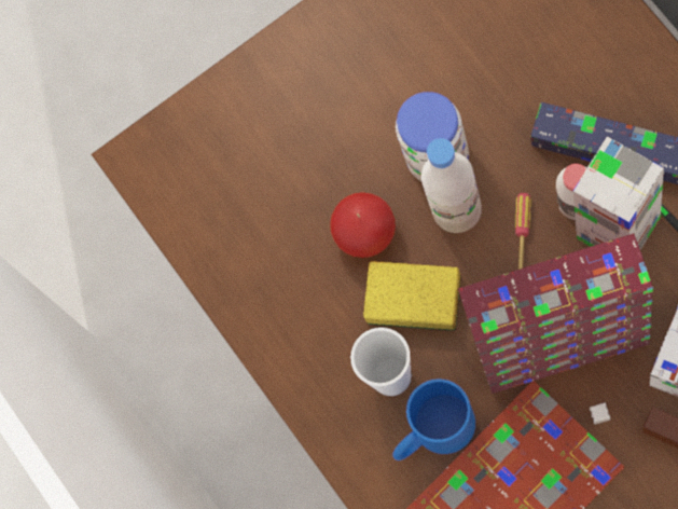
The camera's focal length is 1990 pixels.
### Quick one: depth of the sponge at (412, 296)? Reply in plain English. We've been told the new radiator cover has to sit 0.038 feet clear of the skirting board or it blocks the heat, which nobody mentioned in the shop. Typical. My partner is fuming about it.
About 8 feet.

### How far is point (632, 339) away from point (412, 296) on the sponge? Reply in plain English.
That's roughly 1 foot.

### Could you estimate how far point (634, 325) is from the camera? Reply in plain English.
7 feet.

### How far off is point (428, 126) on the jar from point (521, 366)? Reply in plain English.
I'd say 1 foot.

